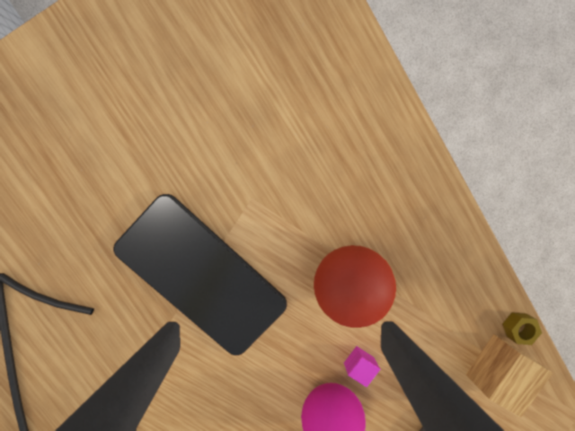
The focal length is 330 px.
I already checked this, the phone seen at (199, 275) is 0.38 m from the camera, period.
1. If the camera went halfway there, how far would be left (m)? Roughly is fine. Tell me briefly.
Going by the figure you gave, it's 0.19 m.
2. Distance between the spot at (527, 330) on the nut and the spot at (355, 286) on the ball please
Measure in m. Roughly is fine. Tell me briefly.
0.26 m
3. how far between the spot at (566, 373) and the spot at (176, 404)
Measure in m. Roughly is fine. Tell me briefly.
0.5 m
